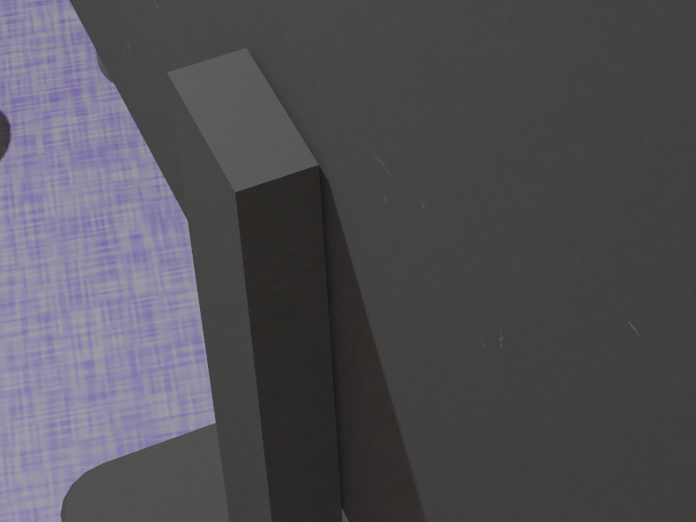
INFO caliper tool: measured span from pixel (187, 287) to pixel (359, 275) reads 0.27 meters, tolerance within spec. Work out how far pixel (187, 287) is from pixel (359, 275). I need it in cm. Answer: 27 cm
